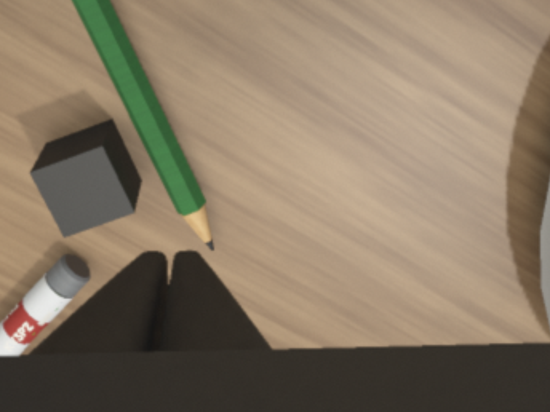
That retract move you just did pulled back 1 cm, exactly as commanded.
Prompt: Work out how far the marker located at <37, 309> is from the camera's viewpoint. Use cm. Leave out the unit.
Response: 26.1

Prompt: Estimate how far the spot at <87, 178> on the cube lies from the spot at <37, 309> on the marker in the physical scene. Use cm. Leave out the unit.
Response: 5.6

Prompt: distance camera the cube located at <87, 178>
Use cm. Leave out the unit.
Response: 23

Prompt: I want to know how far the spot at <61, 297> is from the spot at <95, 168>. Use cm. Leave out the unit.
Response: 5.3

